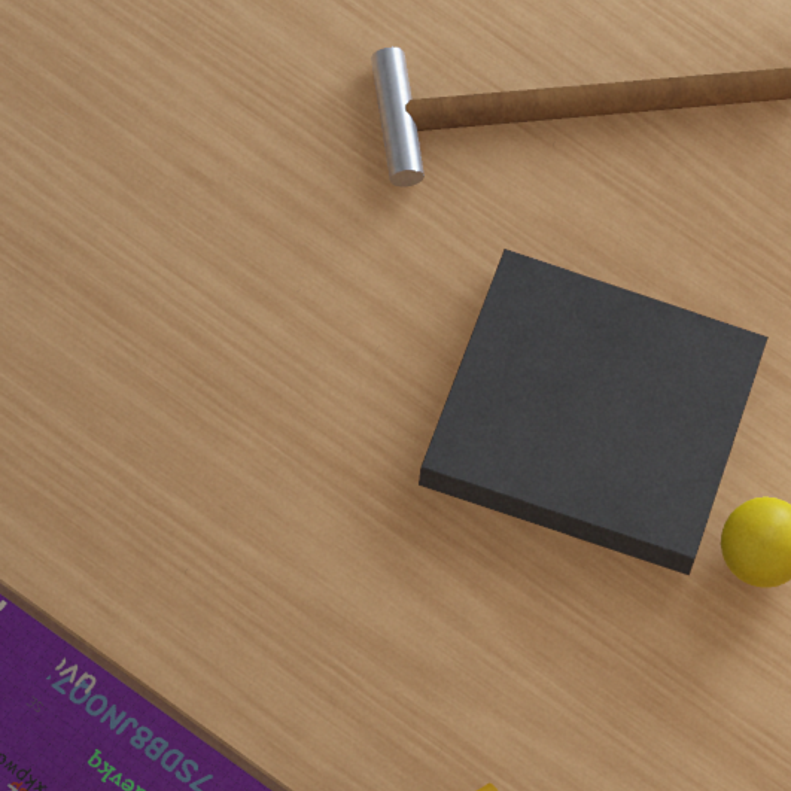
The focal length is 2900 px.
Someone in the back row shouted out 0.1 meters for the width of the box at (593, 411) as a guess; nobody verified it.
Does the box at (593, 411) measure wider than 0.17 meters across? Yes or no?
yes
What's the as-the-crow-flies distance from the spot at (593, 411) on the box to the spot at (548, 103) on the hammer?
~0.27 meters
